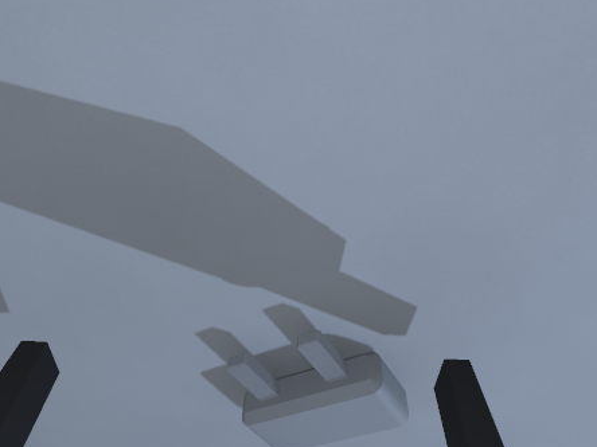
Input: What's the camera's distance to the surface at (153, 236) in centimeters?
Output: Approx. 11.6 cm
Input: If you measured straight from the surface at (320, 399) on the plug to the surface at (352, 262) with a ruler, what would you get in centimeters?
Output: Approx. 4.3 cm
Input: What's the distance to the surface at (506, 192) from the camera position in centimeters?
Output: Approx. 10.4 cm
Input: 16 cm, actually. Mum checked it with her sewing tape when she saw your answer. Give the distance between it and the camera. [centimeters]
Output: 16 cm
